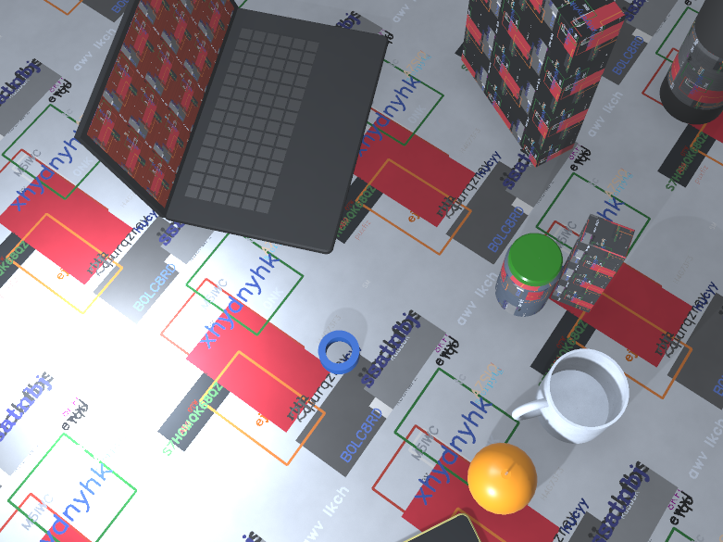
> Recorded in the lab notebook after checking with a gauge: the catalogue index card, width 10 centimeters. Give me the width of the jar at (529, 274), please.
Roughly 6 centimeters.
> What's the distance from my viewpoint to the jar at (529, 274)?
Roughly 102.1 centimeters.
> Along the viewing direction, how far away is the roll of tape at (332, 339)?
Roughly 110.8 centimeters.
